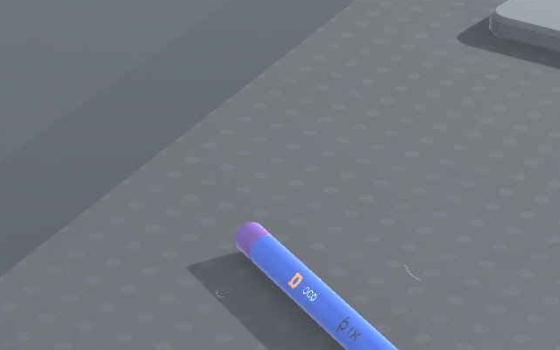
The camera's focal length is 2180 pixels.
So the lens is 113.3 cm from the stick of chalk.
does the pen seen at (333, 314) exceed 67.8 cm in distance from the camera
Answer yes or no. no
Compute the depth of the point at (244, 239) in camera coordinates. 62 cm
